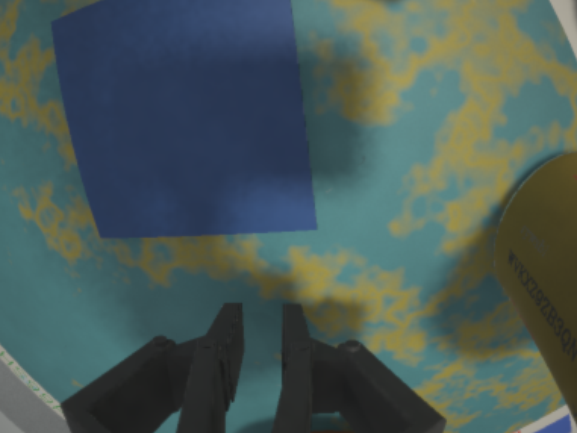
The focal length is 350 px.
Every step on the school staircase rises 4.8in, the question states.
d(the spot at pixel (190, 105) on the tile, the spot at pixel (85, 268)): 3.8in
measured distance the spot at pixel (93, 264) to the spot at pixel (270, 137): 4.1in
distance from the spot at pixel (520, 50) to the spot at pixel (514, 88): 0.5in
